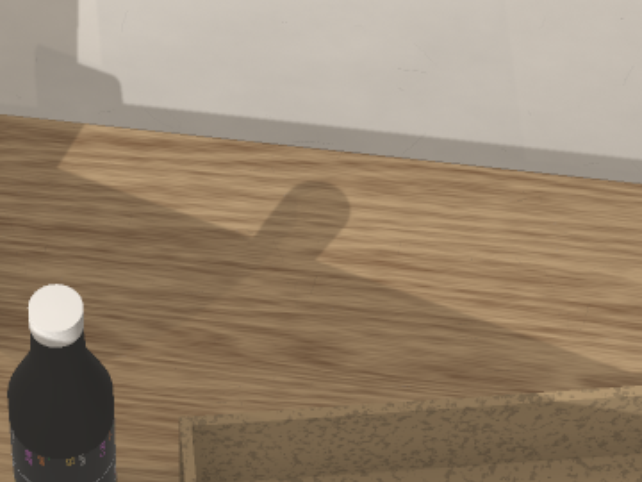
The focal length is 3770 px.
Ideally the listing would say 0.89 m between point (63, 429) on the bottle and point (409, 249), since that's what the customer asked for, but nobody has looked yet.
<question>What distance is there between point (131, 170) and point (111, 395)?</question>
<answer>About 0.28 m</answer>
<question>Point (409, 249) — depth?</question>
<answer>About 2.34 m</answer>
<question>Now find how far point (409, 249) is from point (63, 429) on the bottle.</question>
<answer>About 0.33 m</answer>
